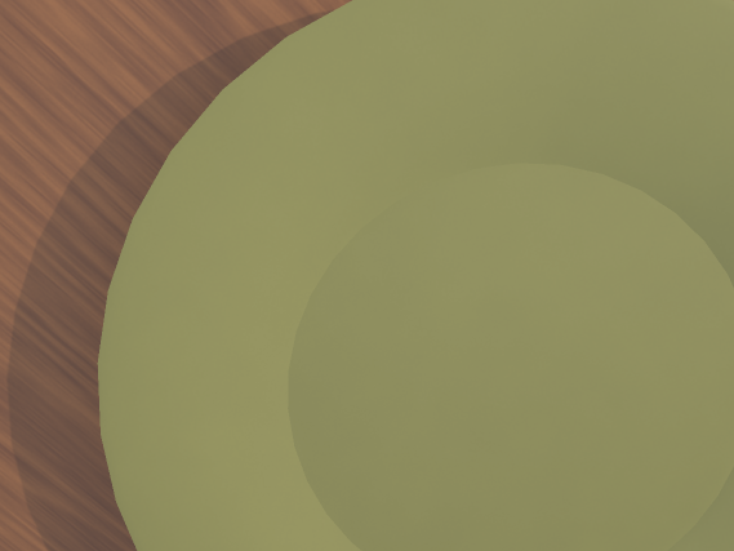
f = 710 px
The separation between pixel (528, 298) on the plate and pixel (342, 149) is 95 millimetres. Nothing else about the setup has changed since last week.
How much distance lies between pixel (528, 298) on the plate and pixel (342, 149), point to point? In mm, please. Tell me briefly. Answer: Pixel (528, 298) on the plate and pixel (342, 149) are 95 millimetres apart.
